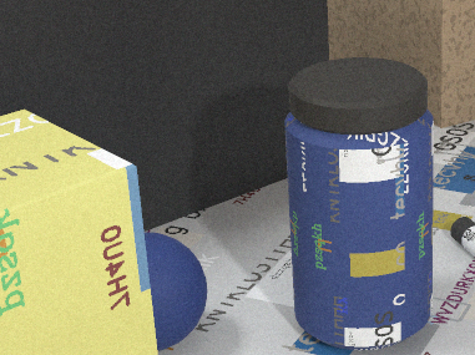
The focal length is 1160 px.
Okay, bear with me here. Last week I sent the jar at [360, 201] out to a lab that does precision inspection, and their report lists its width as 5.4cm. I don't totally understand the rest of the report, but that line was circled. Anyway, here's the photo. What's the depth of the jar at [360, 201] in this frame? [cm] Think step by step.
True span = 5.4 cm (from the question)
Edges: (289, 203), (431, 203)
Span in the image = 431 - 289 = 142 px
Depth = focal length × true span / span in the image = 1160 × 5.4 / 142 = 44.1 cm
